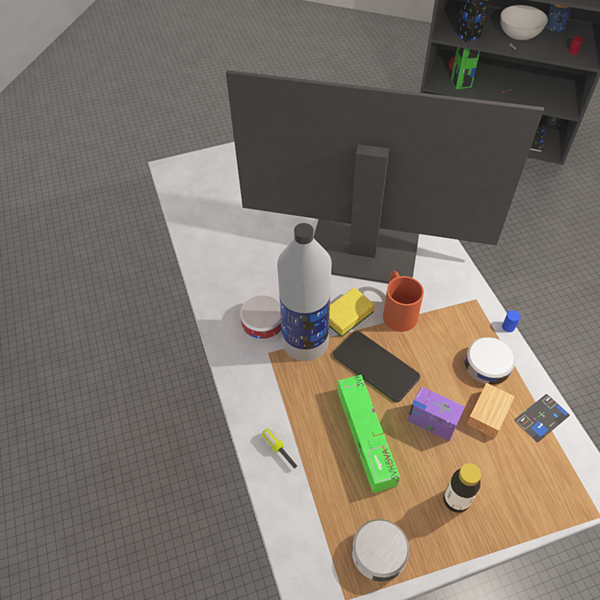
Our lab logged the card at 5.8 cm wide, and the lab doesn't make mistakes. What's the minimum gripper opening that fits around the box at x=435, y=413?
8.5 cm
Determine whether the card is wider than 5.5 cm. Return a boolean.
True
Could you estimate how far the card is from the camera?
122.3 cm
